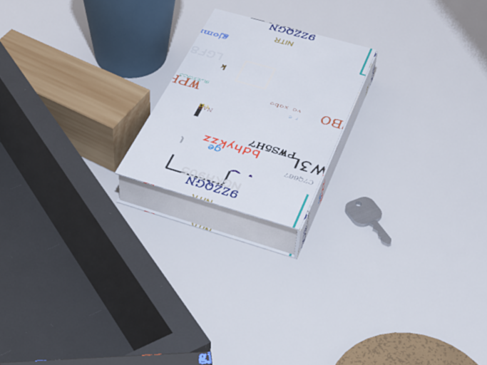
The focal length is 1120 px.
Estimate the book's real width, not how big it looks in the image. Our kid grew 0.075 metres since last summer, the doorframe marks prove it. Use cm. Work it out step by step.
Depth ≈ 72.8 cm
Edges: (164, 91), (336, 164)
Size in the image = √((336 - 164)² + (164 - 91)²) = 187 px
Physical size = depth × size in the image / focal length = 72.8 × 187 / 1120 = 12.2 cm
